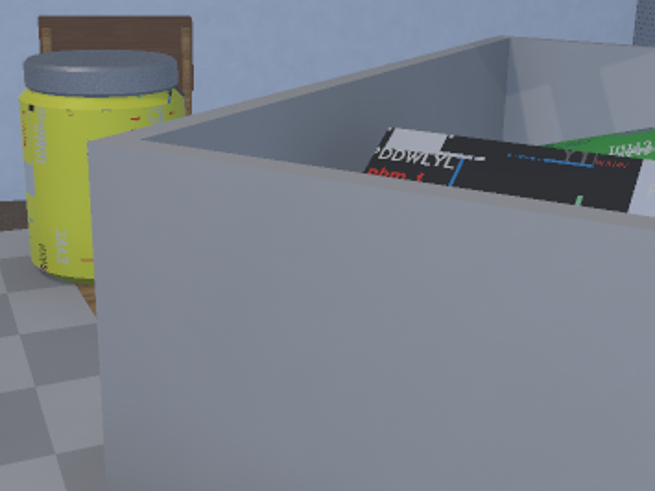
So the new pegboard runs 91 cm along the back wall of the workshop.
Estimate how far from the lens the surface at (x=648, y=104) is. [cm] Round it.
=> 55 cm
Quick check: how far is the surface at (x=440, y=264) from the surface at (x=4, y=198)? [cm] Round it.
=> 376 cm
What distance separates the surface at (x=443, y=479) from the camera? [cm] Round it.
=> 24 cm
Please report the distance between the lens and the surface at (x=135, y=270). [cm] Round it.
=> 27 cm
